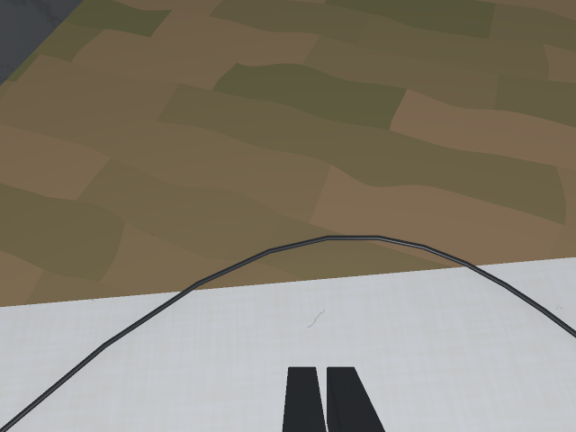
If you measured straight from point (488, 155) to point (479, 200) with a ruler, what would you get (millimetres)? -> 40
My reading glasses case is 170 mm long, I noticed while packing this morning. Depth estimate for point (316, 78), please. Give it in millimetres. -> 342
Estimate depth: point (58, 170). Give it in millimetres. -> 308
